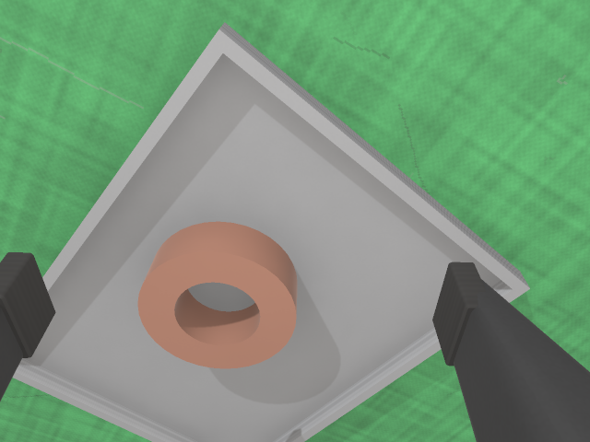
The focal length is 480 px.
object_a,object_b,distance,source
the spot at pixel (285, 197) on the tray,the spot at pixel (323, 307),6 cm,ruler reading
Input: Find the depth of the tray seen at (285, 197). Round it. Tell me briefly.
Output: Depth: 19 cm.
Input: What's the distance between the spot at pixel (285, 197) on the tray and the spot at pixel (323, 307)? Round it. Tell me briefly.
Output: Straight line: 6 cm.
